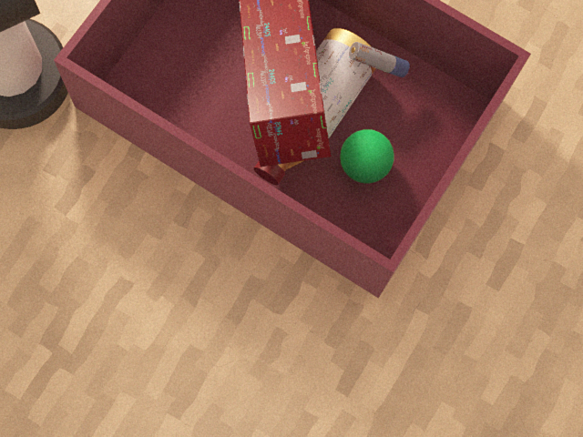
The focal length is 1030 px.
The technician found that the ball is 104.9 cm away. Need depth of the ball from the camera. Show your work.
Depth = 104.9 cm, as given
So the depth is 104.9 cm.
